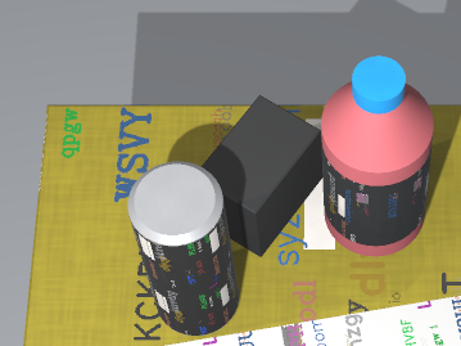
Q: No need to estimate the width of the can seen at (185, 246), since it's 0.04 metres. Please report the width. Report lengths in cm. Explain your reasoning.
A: Real span = 4.0 cm (your figure)
There's nothing to calculate: the width is 4.0 cm.
